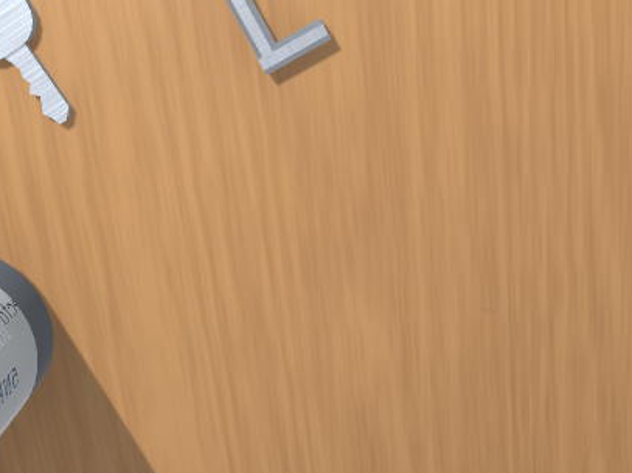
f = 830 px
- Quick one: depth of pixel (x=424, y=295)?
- roughly 27 cm
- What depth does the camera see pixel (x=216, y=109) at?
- roughly 25 cm
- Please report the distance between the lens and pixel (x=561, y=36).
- roughly 24 cm
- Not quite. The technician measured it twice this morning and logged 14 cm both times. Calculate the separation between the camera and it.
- 14 cm
